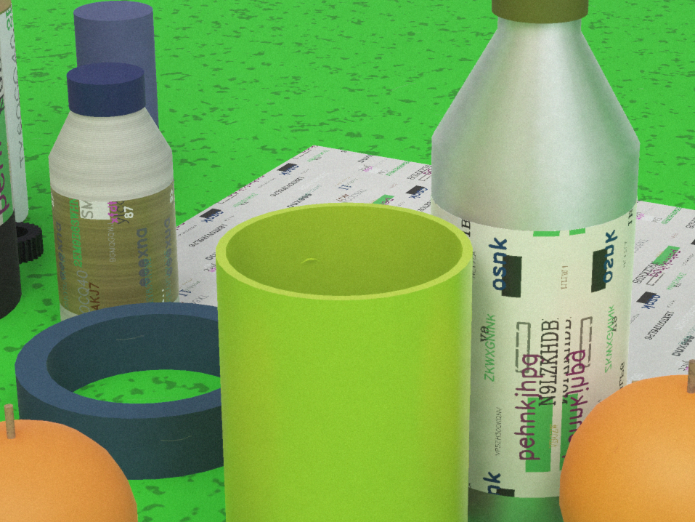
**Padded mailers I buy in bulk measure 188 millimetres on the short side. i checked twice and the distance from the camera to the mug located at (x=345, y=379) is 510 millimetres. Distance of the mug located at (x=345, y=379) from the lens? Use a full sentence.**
The camera sees the mug located at (x=345, y=379) at a depth of 510 millimetres.

